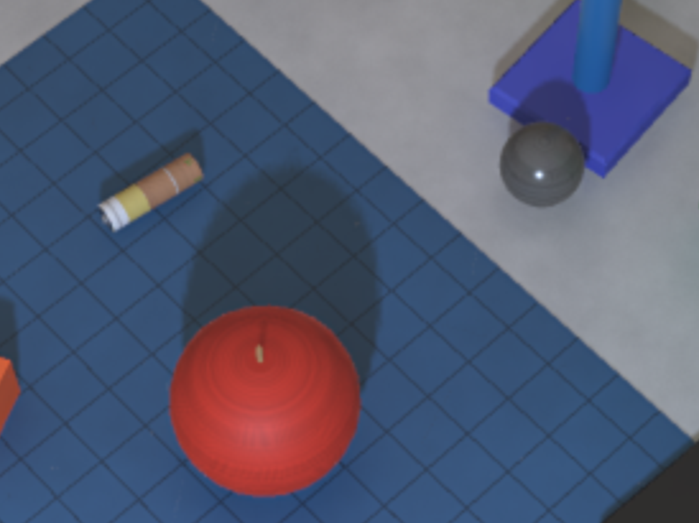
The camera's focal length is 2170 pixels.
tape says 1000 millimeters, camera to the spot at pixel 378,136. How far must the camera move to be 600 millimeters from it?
400 millimeters.

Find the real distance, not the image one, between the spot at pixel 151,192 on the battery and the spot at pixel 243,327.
Approximately 124 millimeters.

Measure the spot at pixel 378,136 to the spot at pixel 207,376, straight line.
Approximately 185 millimeters.

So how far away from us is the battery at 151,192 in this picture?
Approximately 972 millimeters.

